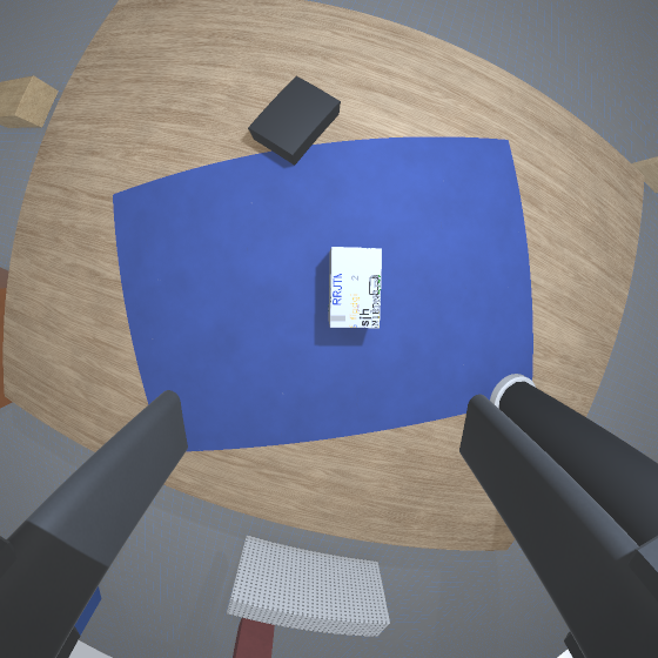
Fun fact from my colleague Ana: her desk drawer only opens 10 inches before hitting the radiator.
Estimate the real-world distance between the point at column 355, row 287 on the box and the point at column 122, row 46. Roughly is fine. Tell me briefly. 25 inches
